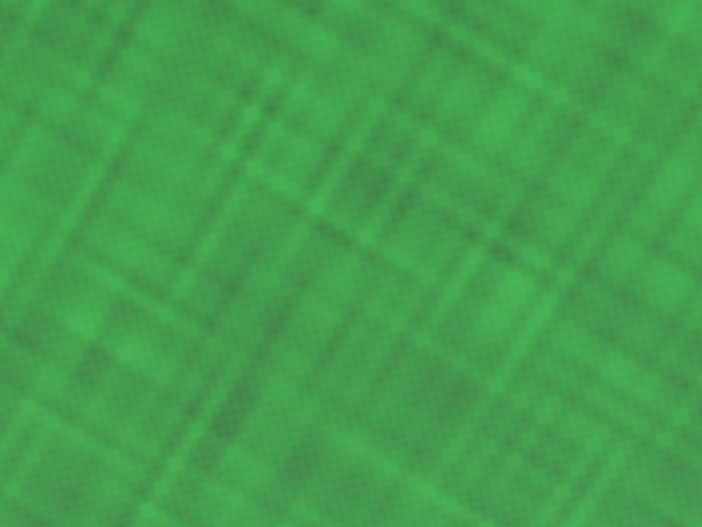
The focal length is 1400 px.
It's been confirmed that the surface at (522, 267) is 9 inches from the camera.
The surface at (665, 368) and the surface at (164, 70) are 4 inches apart.
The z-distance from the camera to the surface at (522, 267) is 9 inches.
